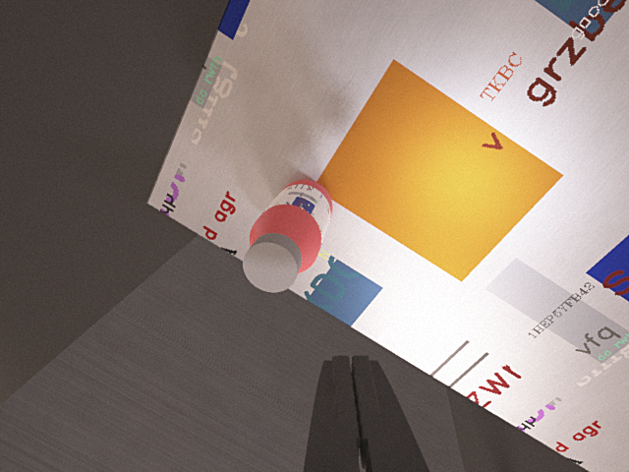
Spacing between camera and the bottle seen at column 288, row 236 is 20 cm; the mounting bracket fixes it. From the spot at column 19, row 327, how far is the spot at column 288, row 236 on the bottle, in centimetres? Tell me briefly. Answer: 179.9 cm
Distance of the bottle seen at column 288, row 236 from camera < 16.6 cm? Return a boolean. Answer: false
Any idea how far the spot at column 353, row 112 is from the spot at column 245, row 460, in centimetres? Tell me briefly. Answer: I get 34.5 cm.
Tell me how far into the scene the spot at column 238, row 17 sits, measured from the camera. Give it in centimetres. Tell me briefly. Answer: 24.3 cm.
